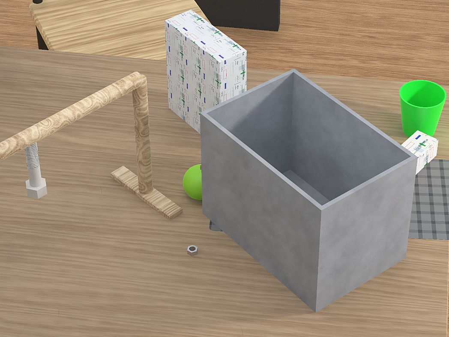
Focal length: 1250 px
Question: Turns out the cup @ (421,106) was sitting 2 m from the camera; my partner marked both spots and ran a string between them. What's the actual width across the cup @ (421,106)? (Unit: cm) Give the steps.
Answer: Depth ≈ 200.0 cm (your figure)
Edges: (400, 108), (442, 107)
Size in pixels = √((442 - 400)² + (108 - 107)²) = 42 px
True size = depth · size in pixels / focal length = 200.0 · 42 / 1250 = 6.7 cm
